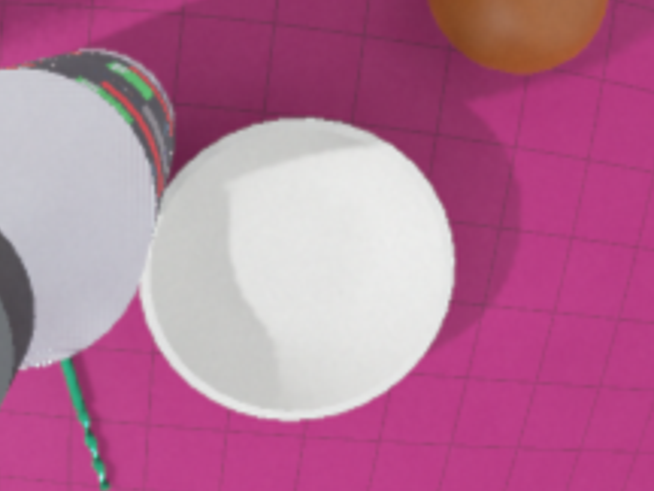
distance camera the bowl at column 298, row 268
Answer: approx. 26.4 centimeters
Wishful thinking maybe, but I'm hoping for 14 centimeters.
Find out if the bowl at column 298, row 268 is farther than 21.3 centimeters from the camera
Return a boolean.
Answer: true
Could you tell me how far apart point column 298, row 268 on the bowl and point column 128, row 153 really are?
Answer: approx. 13.6 centimeters
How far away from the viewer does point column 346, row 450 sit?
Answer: approx. 29.1 centimeters
